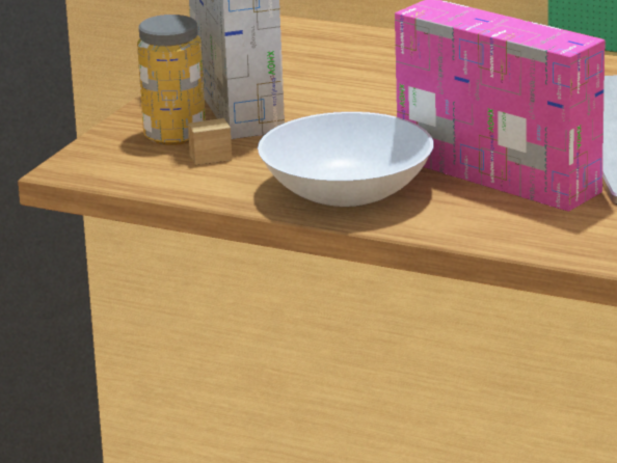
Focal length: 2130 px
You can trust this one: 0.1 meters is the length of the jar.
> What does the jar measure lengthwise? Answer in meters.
0.1
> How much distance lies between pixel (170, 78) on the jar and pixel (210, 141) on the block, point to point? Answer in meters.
0.06
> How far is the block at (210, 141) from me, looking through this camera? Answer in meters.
1.61
